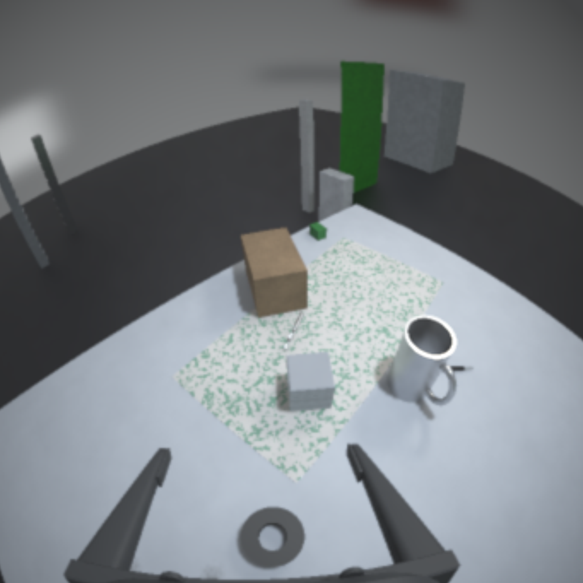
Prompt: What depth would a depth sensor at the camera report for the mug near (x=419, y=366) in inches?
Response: 14.5 inches

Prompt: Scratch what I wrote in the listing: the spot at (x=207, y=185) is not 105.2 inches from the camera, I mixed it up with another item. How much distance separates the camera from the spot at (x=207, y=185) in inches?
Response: 108.1 inches

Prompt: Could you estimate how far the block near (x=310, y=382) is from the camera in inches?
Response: 15.1 inches

